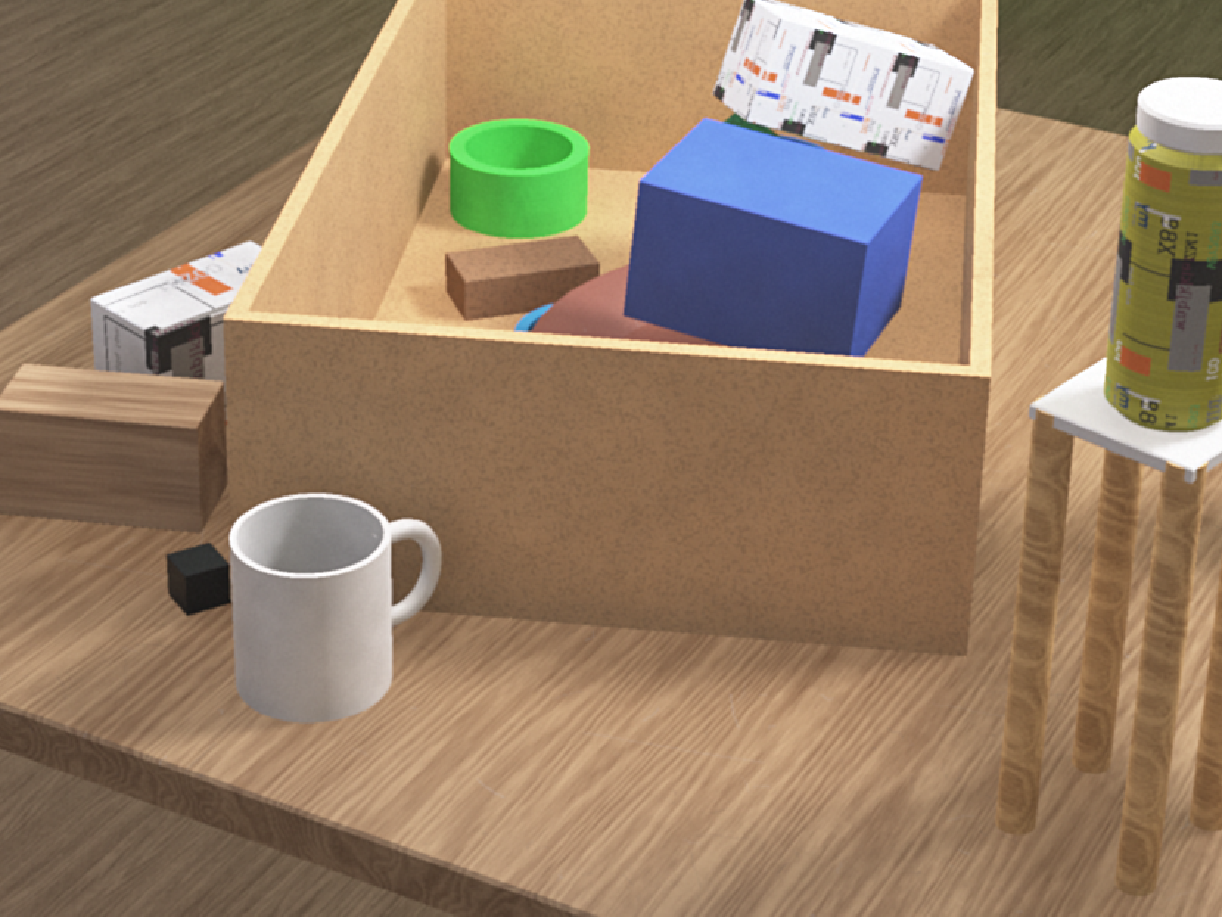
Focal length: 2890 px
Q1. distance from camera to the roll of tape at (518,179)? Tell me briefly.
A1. About 1.97 m from the camera.

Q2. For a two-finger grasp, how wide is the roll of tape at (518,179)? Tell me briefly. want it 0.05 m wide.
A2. Roughly 0.09 m.

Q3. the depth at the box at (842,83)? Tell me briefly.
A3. Looks like 1.82 m.

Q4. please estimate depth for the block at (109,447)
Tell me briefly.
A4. About 1.62 m.

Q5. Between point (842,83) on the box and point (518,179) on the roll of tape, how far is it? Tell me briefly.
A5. About 0.27 m, straight-line.

